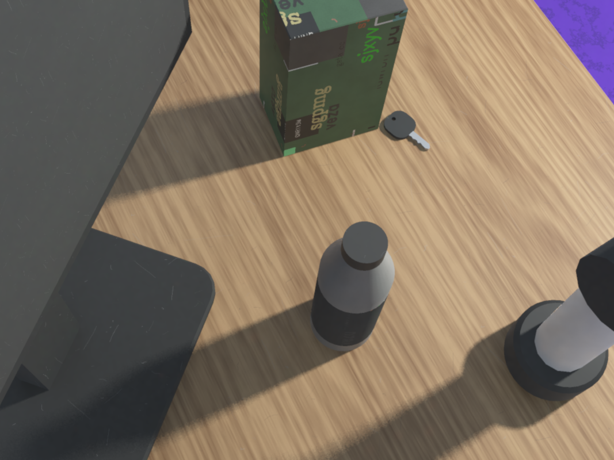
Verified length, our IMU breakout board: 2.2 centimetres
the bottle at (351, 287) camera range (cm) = 54.1
